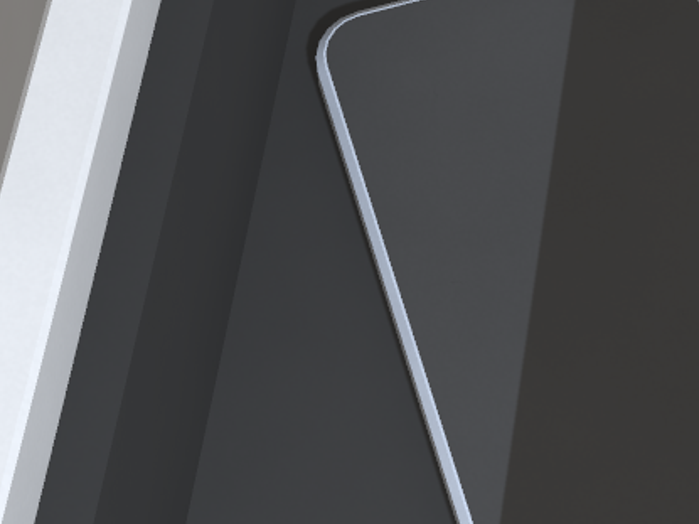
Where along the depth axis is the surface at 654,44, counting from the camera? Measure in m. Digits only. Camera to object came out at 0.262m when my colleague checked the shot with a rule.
0.262
